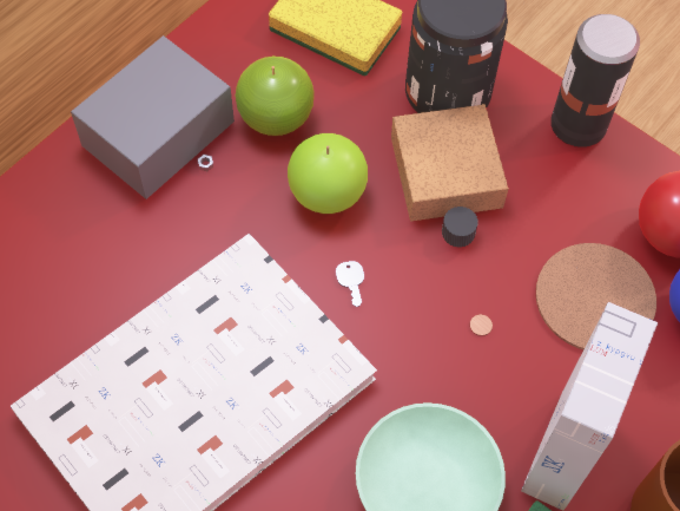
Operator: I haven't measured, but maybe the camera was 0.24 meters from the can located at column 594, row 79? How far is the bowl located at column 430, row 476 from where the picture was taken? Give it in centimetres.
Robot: about 93.2 centimeters
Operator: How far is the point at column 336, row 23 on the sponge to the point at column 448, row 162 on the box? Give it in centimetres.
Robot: about 19.2 centimeters
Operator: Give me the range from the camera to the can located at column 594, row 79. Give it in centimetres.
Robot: about 99.3 centimeters
